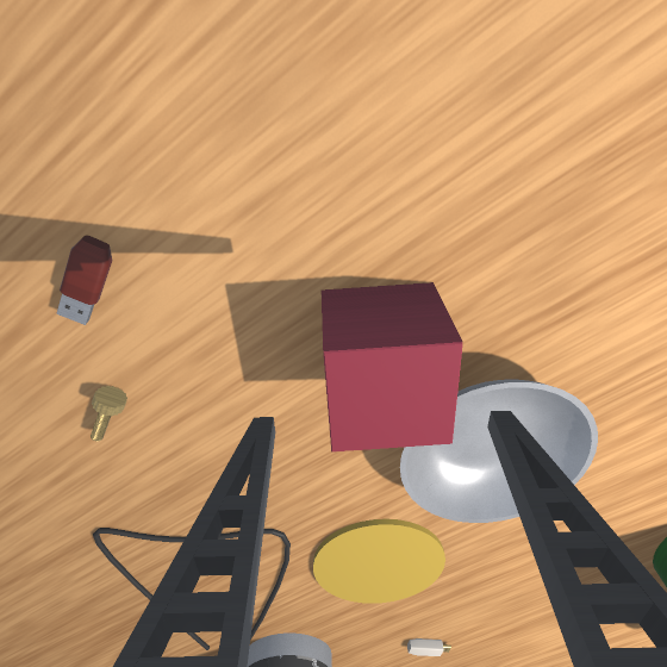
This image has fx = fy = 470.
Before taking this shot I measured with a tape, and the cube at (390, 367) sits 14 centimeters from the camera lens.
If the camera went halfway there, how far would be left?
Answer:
It works out to 7 centimeters.
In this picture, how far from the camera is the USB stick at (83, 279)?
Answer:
It's 15.7 centimeters away.
